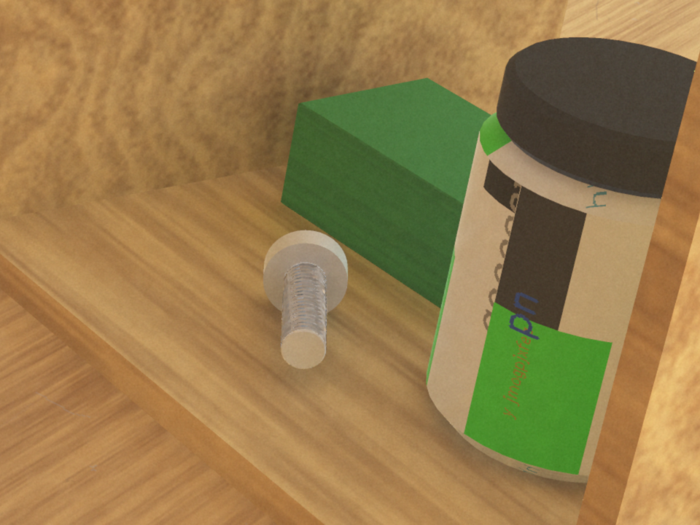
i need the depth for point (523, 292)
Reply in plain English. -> Roughly 0.58 m.
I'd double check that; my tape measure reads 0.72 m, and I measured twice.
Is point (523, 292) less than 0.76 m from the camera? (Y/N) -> Y
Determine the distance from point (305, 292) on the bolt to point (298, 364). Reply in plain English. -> Straight line: 0.03 m.
